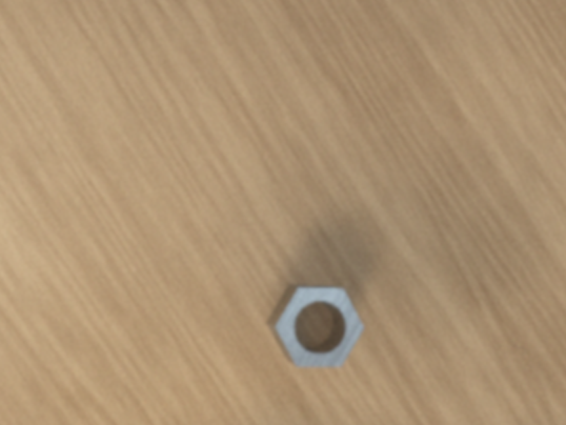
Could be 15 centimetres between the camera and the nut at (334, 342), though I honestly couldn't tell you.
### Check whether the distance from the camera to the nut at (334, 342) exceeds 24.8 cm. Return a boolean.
False

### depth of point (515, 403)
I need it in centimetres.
20 cm.

